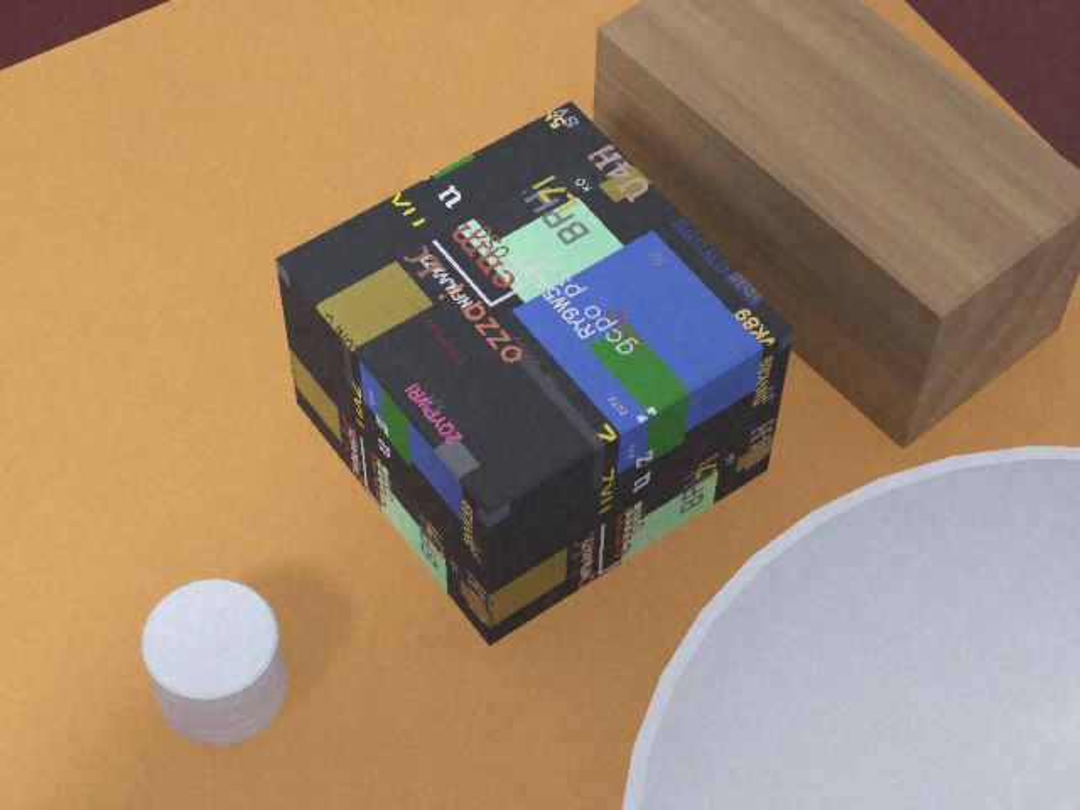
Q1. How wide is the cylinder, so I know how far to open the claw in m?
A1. 0.026 meters

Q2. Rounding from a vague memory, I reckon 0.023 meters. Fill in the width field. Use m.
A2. 0.026 meters

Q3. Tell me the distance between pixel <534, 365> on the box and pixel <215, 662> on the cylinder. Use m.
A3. 0.087 meters

